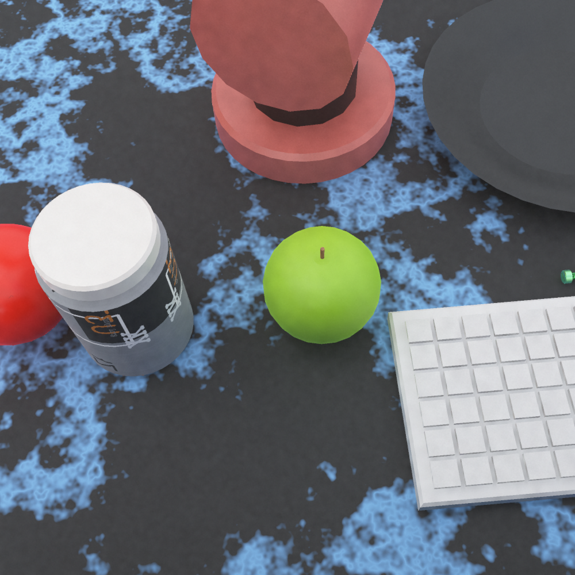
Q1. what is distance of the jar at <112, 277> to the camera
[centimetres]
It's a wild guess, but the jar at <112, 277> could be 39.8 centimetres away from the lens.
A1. The camera is separated from the jar at <112, 277> by 37.6 centimetres.

